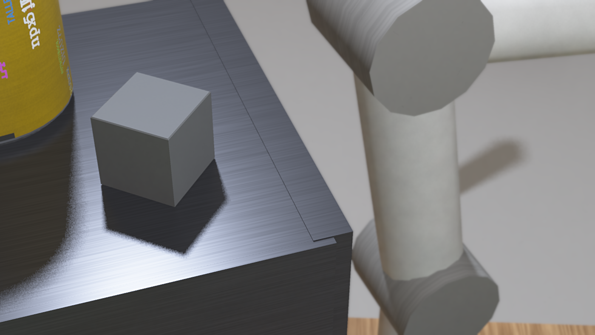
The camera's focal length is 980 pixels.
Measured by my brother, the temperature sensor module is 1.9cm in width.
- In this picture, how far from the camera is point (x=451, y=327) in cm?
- 77.3cm
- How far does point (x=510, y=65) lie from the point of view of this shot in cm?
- 250.4cm
